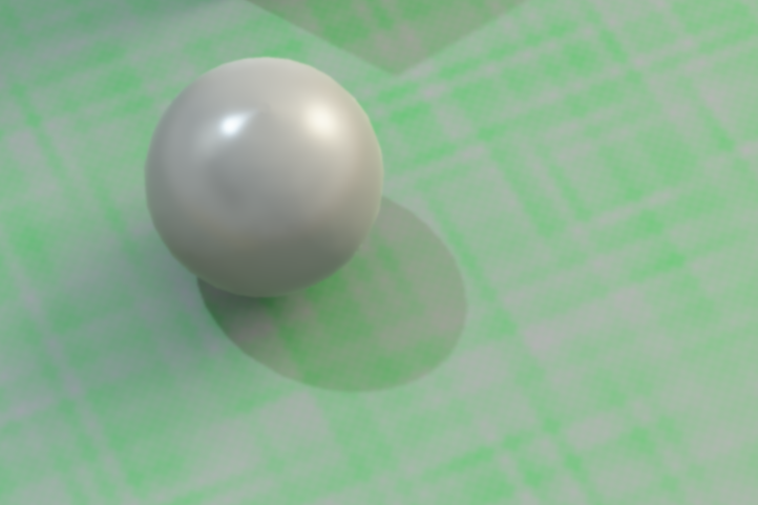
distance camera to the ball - 0.443 metres
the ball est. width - 0.042 metres
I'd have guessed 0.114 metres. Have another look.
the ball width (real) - 0.042 metres
